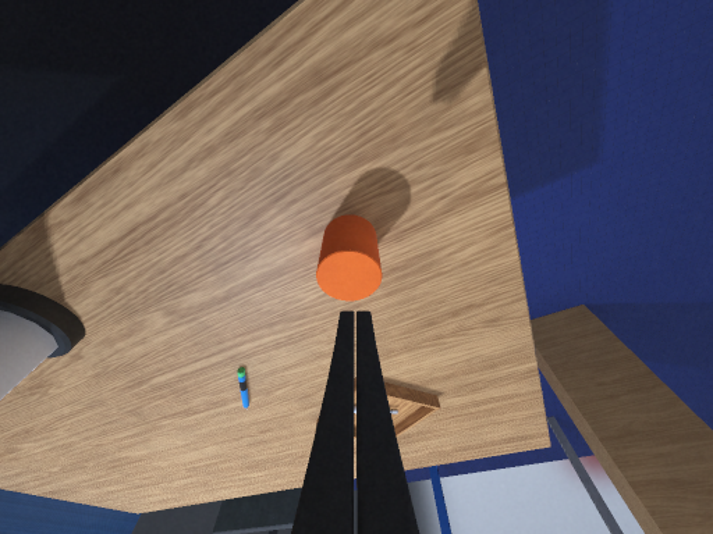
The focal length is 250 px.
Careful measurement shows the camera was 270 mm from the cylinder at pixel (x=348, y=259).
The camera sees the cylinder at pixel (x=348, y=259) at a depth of 270 mm.
